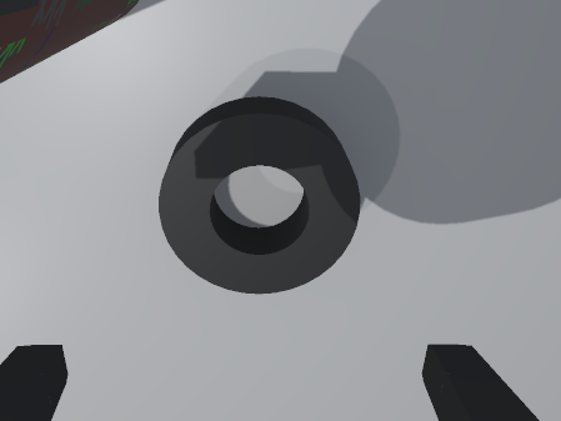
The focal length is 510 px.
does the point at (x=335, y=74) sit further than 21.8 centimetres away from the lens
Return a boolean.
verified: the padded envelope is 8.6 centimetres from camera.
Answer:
false
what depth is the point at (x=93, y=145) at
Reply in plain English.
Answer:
16.9 centimetres, roughly.
